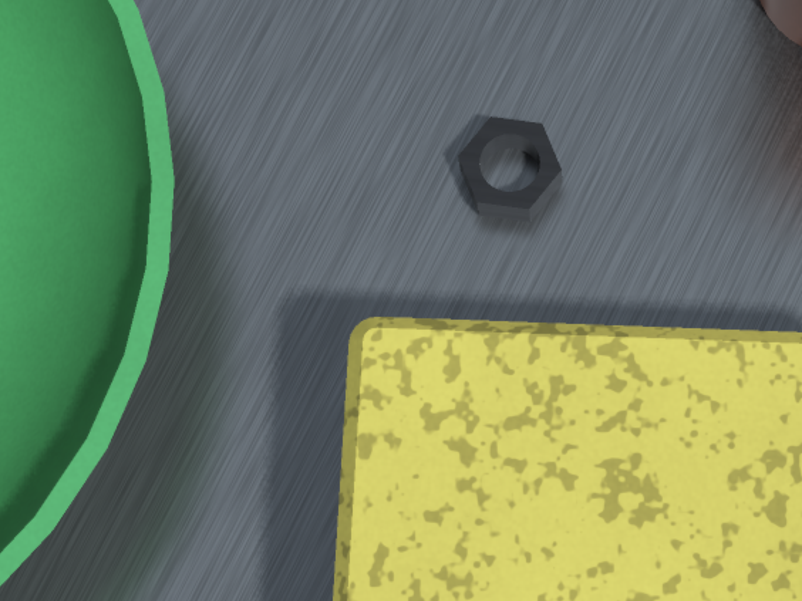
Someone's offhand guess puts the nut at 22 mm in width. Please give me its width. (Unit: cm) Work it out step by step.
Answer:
Depth ≈ 43.8 cm
Edge pixels: (468, 186), (554, 151)
Apparent span = sqrt((554 - 468)^2 + (186 - 151)^2) = 93 px
Focal length ≈ 3110 px
Real span = depth * apparent span / focal length = 43.8 * 93 / 3110 = 1.3 cm
